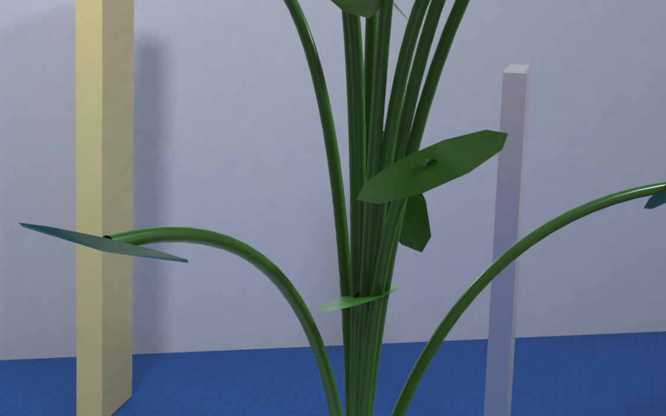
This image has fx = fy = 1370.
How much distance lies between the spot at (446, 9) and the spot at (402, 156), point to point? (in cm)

The distance is about 315.2 centimetres.

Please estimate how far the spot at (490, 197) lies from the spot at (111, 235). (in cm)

About 336.1 centimetres apart.

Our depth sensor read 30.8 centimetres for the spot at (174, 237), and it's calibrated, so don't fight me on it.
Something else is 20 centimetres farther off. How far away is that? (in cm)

Going by the figure you gave, it's 50.8 centimetres.

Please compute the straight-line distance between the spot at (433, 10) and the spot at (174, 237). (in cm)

10.4 centimetres

